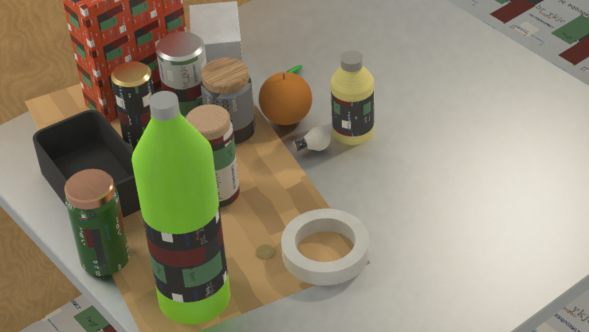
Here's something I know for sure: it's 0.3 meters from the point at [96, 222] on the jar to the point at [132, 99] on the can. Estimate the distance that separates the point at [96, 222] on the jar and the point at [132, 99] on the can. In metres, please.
0.3 meters

